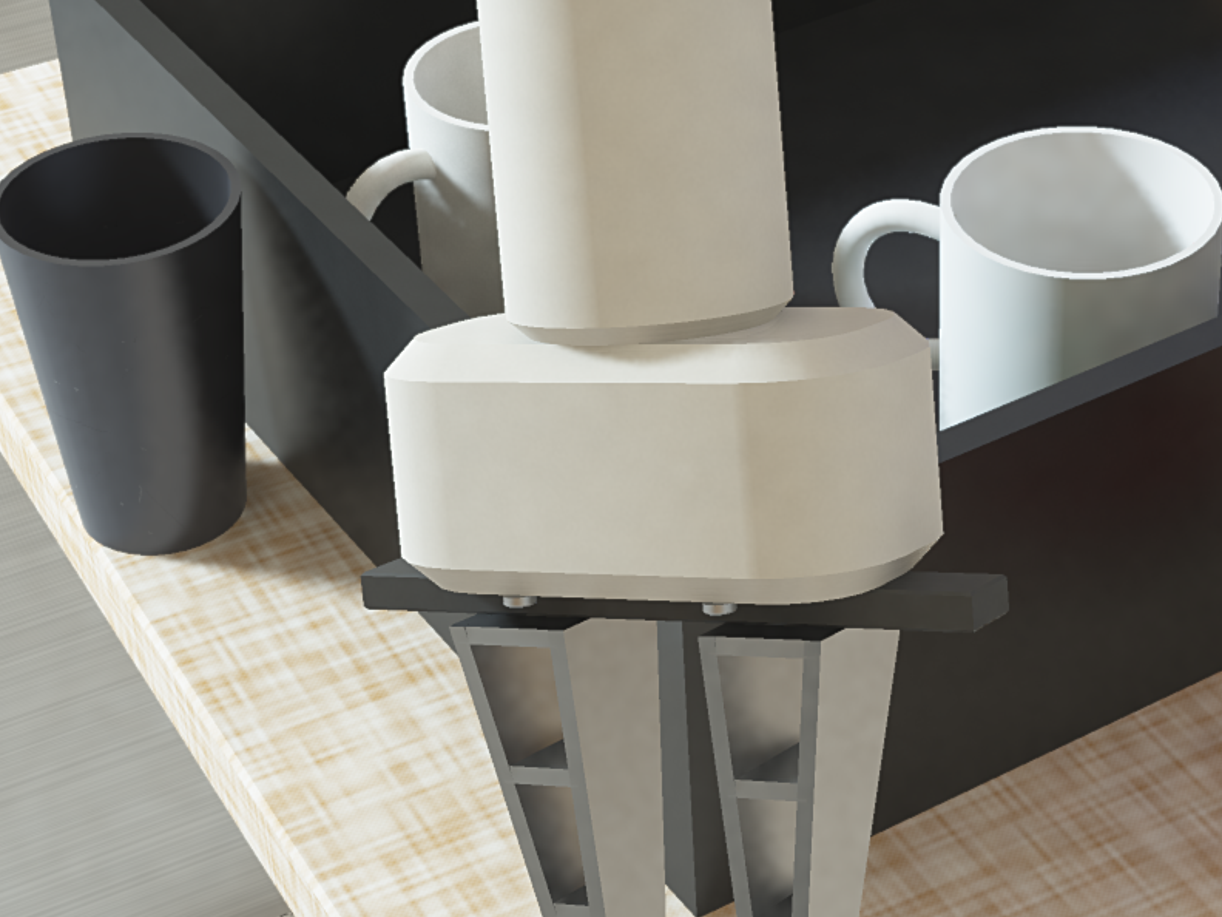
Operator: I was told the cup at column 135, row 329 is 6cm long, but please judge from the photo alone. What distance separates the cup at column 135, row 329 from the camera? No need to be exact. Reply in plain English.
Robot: Close to 100cm.
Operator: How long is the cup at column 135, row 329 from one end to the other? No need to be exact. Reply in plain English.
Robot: Looks like 13cm.
